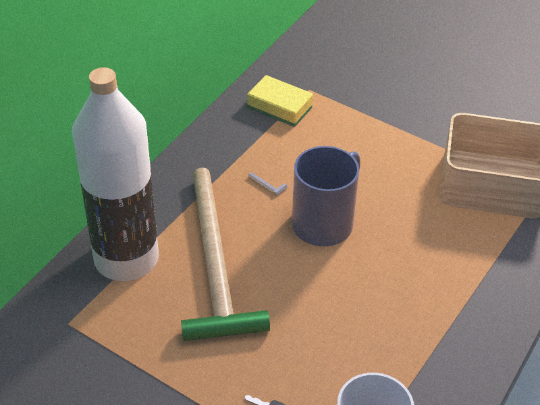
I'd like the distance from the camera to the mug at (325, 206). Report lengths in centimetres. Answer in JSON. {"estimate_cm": 131}
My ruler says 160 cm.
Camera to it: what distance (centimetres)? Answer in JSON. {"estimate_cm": 160}
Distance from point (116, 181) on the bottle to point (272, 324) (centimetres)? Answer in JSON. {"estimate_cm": 33}
